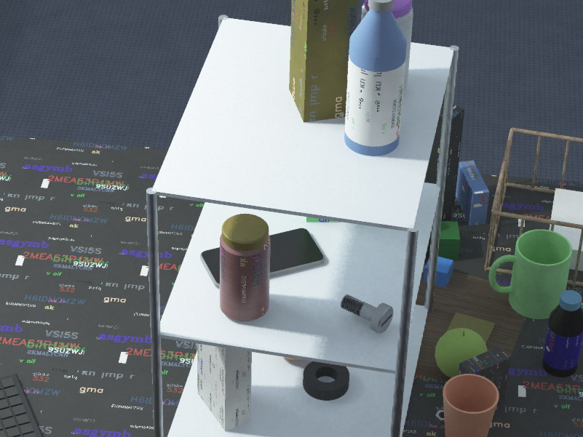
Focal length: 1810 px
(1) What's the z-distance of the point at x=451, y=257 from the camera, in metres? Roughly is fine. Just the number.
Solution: 2.8
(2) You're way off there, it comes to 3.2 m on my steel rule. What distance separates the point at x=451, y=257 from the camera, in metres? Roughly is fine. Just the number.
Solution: 3.2
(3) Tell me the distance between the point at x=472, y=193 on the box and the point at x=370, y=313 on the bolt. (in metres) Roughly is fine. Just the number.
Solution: 0.7
